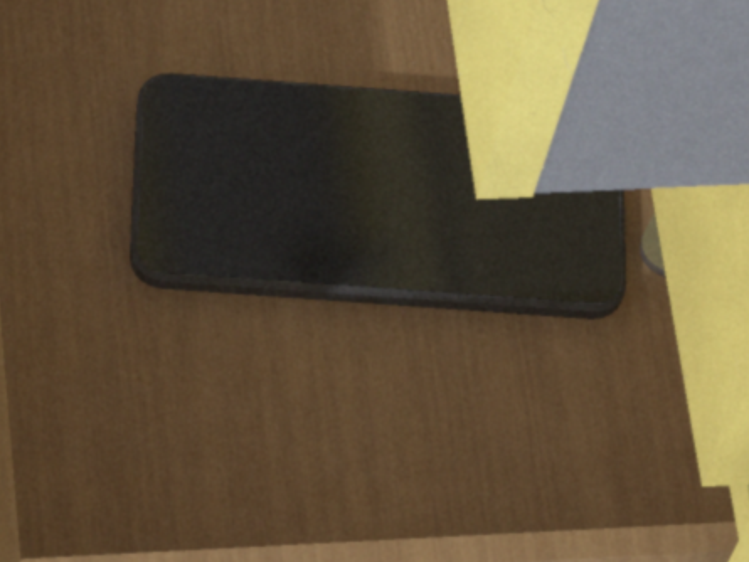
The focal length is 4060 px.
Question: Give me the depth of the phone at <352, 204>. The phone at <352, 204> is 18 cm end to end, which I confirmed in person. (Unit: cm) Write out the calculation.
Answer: Real size = 18.0 cm (as stated)
Endpoints: (133, 178), (623, 213)
Apparent size = √((623 − 133)² + (213 − 178)²) = 491 px
Distance = focal length × real size ÷ apparent size = 4060 × 18.0 ÷ 491 = 148.8 cm
